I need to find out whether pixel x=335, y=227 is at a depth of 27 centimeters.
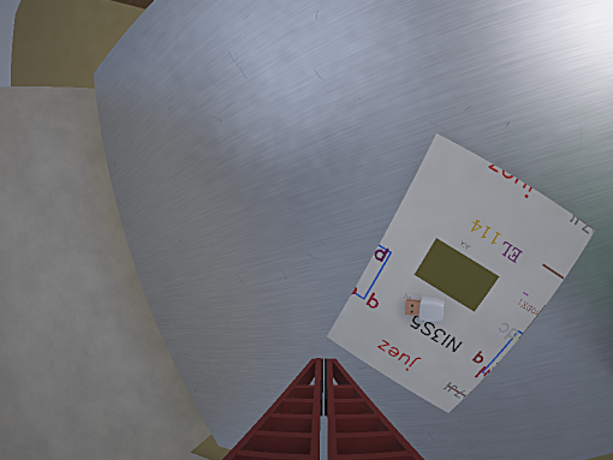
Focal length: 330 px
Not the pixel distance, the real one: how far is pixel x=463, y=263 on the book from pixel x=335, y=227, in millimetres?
116 mm
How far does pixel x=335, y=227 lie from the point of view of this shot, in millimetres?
294 mm
